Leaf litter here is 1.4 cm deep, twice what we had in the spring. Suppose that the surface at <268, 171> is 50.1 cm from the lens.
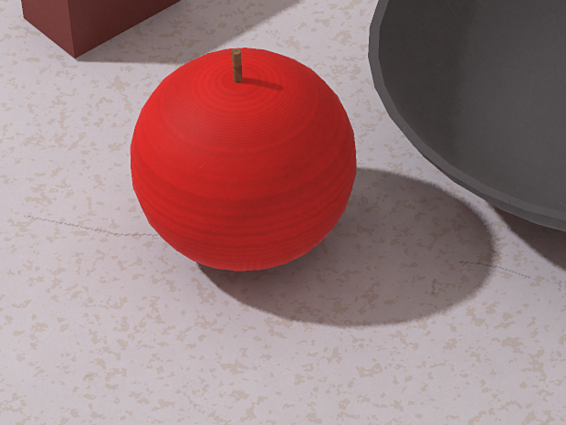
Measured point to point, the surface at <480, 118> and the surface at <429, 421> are 8.7 cm apart.
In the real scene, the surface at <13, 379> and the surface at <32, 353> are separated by 0.8 cm, point to point.
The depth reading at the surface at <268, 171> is 50.1 cm.
